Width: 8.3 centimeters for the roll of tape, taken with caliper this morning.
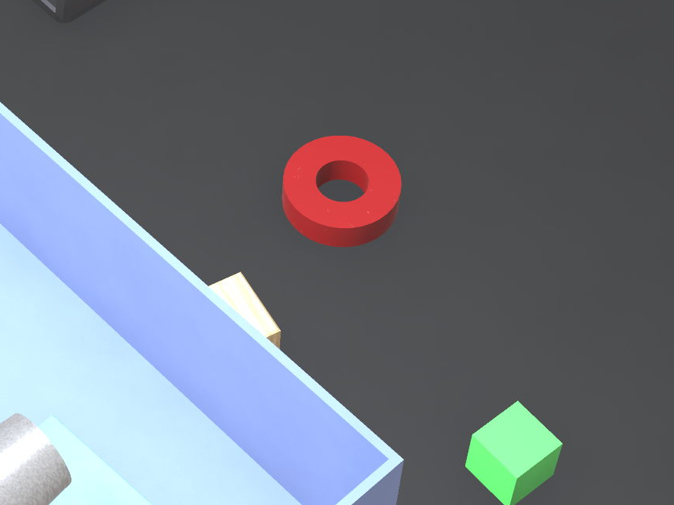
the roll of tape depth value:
131.4 centimeters
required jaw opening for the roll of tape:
8.3 centimeters
